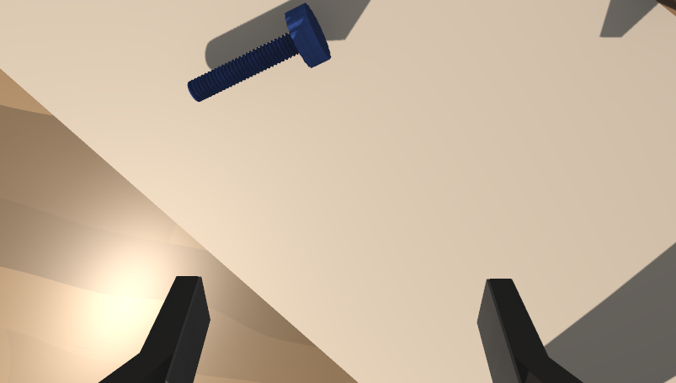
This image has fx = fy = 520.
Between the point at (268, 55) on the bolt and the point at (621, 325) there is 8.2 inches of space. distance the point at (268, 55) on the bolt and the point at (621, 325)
Between the point at (268, 55) on the bolt and the point at (621, 325), the distance is 8.2 inches.

